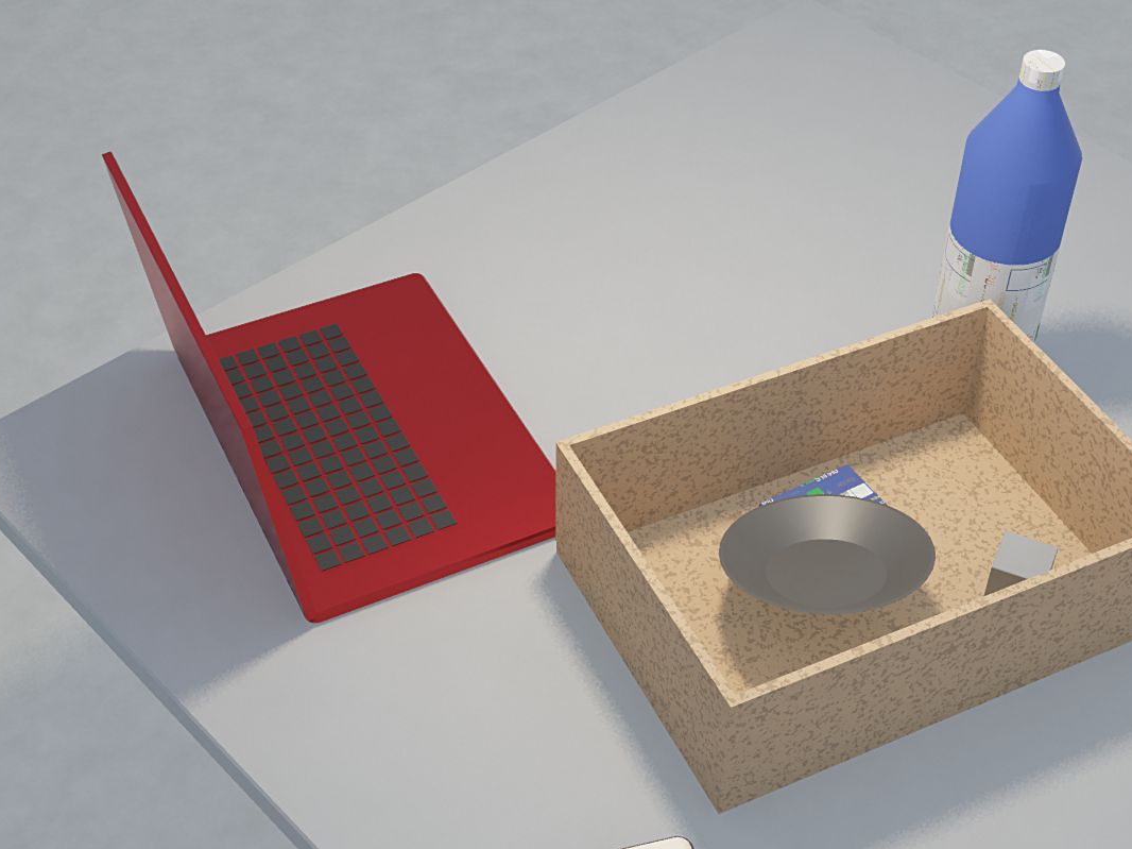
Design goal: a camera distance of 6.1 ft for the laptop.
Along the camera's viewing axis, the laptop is 4.5 ft out.
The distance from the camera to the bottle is 4.2 ft.
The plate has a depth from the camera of 4.1 ft.
